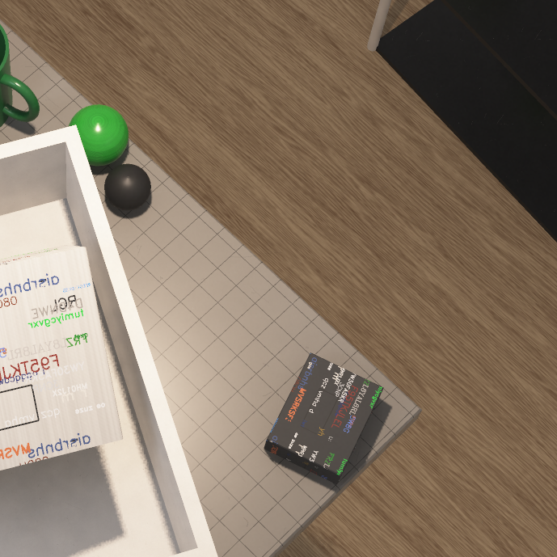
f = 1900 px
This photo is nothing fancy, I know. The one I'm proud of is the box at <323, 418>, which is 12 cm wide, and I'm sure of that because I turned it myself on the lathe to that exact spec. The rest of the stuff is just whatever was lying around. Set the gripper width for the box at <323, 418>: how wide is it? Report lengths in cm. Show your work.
Real size = 12.0 cm (from the question)
There's nothing to calculate: the width is 12.0 cm.
